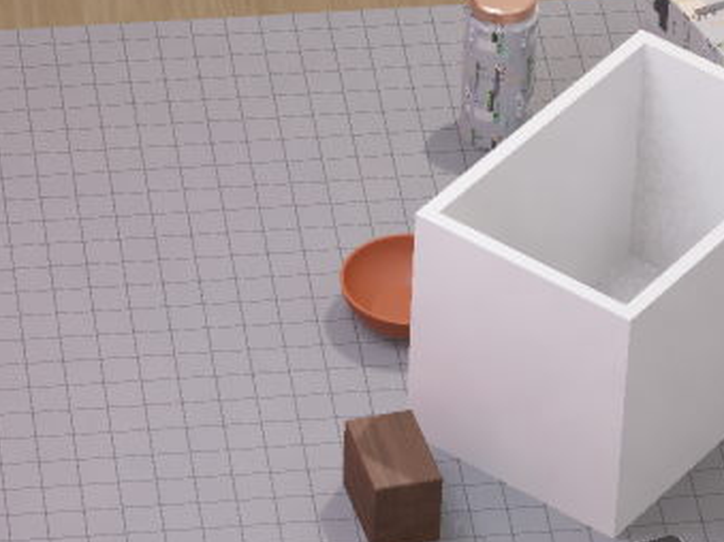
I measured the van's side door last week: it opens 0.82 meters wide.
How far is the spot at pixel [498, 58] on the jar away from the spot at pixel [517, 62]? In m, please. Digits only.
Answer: 0.02
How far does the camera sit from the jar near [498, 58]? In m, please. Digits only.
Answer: 4.77
